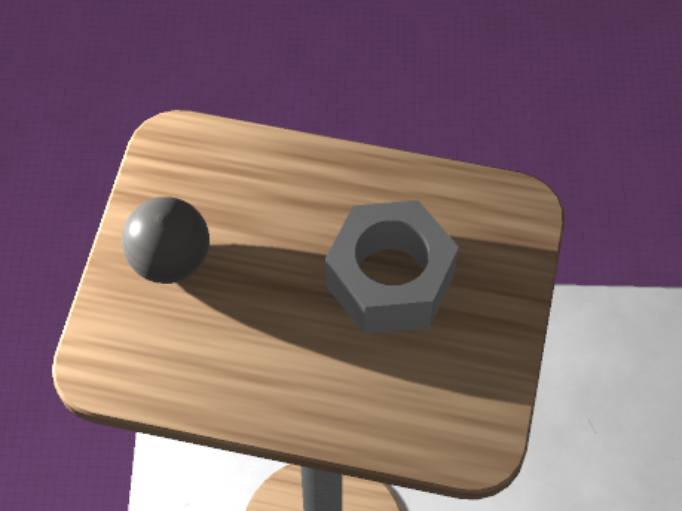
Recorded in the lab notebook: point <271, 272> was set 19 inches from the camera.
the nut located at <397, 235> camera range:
19 inches
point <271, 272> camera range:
19 inches
